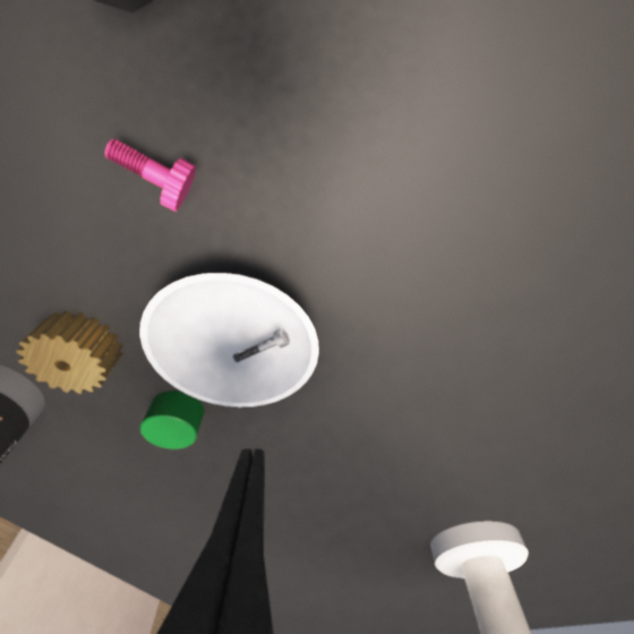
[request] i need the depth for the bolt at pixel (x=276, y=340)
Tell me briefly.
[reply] Estimated at 171mm.
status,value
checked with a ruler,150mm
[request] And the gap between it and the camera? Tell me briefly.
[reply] Depth: 150mm.
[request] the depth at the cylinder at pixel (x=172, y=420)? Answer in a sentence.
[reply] The depth is 175mm.
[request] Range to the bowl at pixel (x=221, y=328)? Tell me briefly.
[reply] Depth: 158mm.
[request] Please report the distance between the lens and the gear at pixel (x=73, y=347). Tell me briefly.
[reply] Depth: 146mm.
